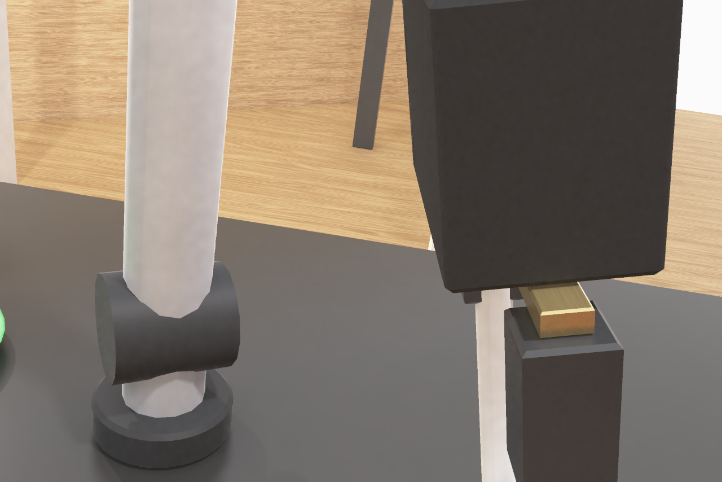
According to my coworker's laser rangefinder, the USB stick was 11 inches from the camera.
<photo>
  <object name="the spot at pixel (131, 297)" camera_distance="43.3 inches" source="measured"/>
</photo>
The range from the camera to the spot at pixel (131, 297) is 43.3 inches.
